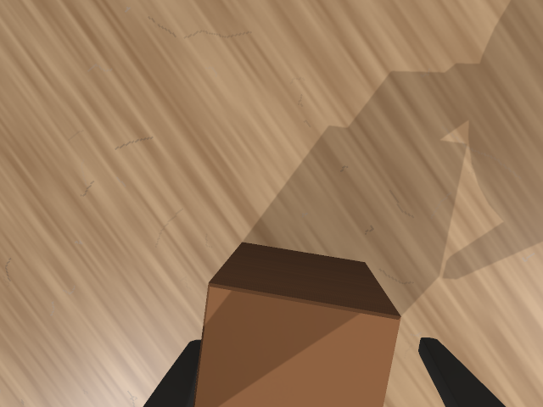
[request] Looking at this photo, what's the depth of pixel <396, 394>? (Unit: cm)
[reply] Around 13 centimetres.
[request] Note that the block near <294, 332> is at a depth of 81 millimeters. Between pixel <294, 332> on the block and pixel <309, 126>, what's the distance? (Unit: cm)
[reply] It comes to 7.3 centimetres.
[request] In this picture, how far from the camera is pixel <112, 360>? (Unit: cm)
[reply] 14 centimetres.
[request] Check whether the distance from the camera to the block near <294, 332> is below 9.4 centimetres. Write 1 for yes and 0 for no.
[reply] 1
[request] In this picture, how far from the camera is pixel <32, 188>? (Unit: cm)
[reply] Depth: 13.5 centimetres.
